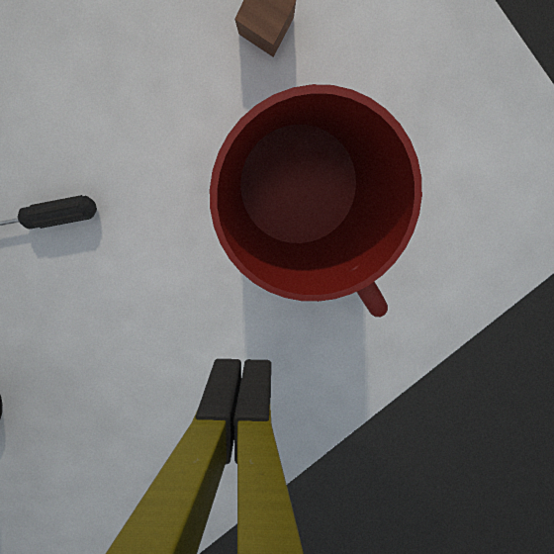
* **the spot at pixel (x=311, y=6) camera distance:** 22.1 centimeters.
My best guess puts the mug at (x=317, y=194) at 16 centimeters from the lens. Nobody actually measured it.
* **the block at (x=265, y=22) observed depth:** 20.2 centimeters.
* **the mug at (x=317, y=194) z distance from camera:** 25 centimeters.
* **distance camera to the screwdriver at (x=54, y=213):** 24.1 centimeters.
